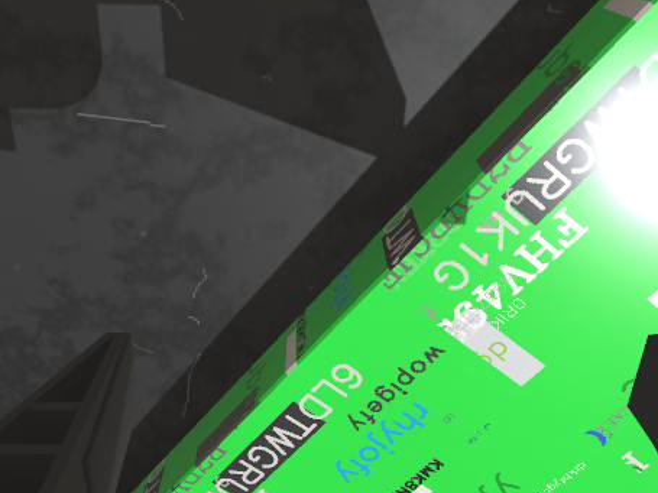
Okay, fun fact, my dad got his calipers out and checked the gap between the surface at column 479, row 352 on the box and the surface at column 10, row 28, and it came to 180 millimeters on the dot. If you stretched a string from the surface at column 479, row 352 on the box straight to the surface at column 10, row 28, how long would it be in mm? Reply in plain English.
The 3D distance between the surface at column 479, row 352 on the box and the surface at column 10, row 28 comes to 180 millimeters.

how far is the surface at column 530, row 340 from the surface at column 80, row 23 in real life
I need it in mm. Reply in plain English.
A straight line from the surface at column 80, row 23 to the surface at column 530, row 340 would be 173 millimeters long.

